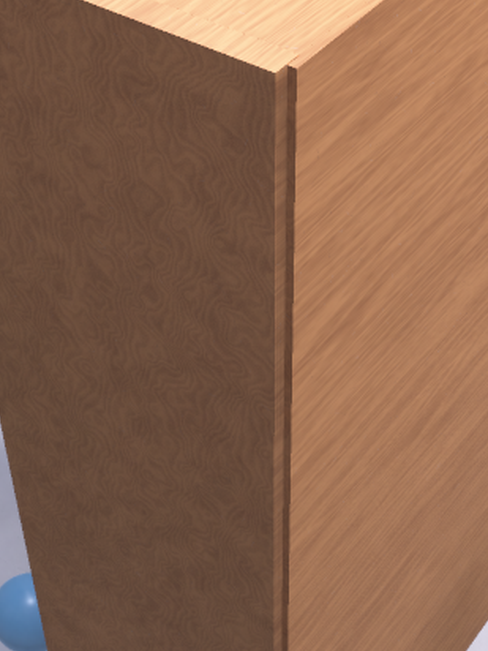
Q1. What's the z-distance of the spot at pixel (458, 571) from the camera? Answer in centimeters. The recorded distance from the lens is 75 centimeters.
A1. 75 centimeters

